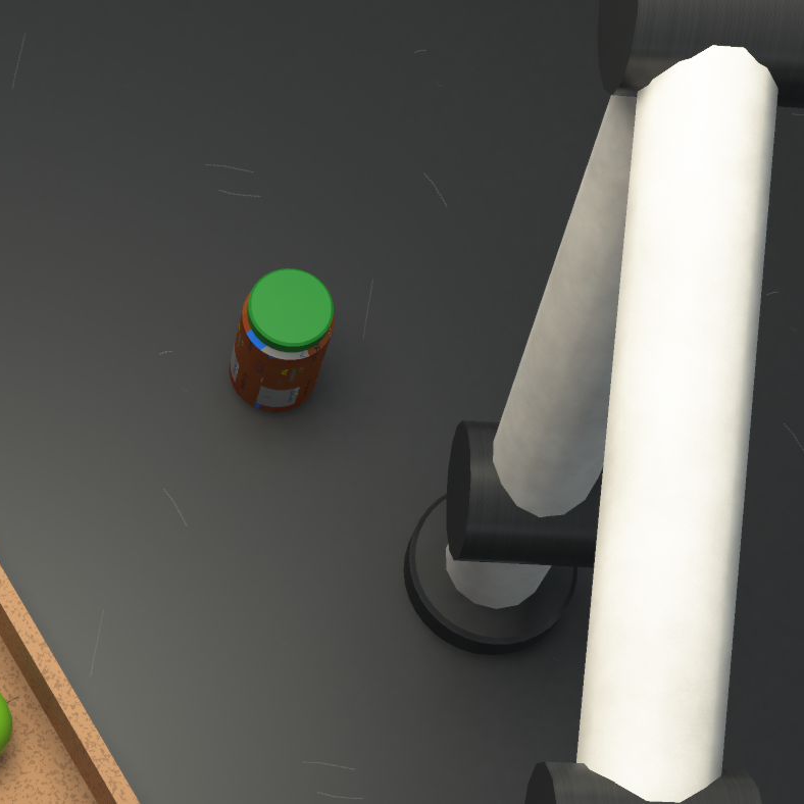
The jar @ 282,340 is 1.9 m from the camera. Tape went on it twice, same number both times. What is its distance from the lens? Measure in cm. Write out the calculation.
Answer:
Depth = 190.0 cm, as given
So the depth is 190.0 cm.
